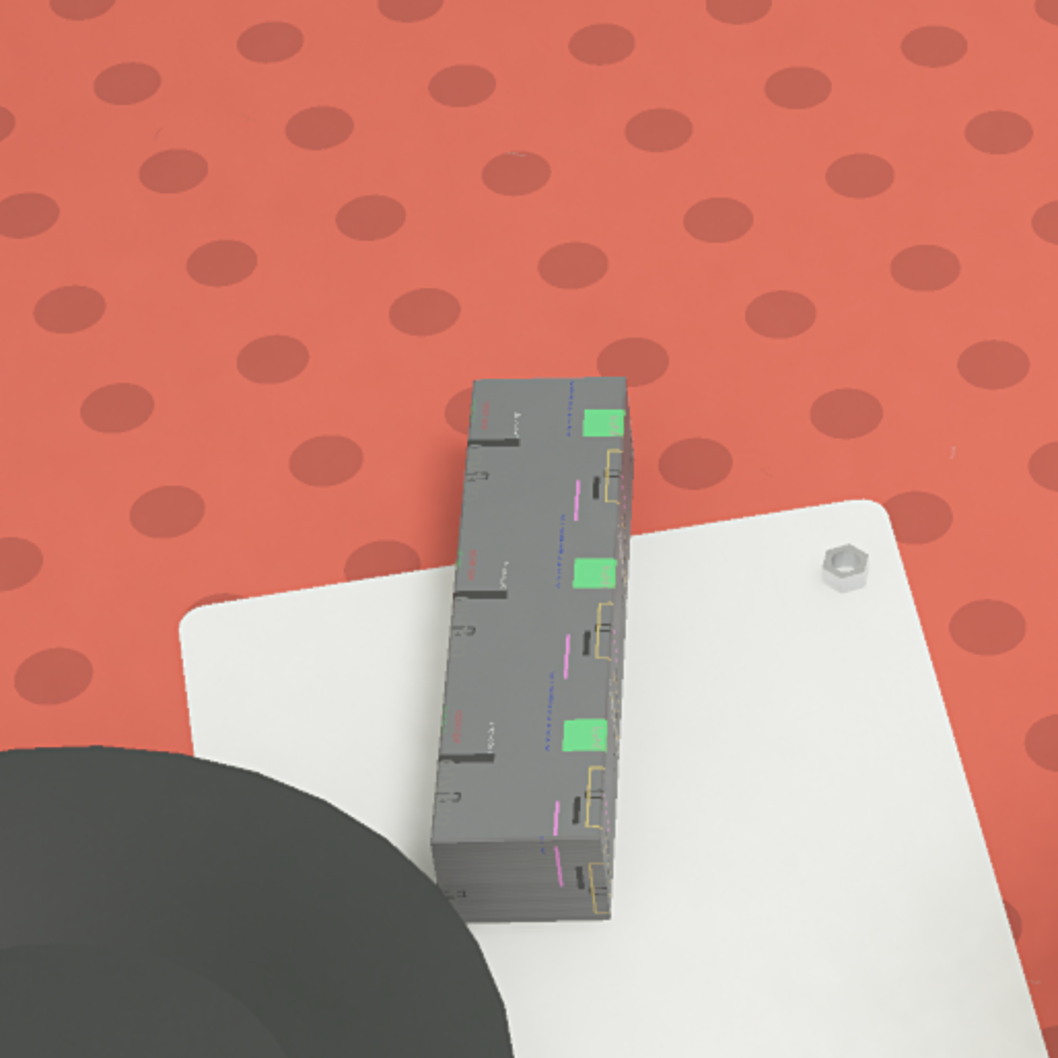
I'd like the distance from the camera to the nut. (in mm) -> 1182
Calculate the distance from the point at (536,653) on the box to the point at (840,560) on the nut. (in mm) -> 112
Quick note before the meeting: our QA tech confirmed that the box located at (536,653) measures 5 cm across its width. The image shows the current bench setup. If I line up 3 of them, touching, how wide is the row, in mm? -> 150
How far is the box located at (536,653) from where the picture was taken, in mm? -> 1144
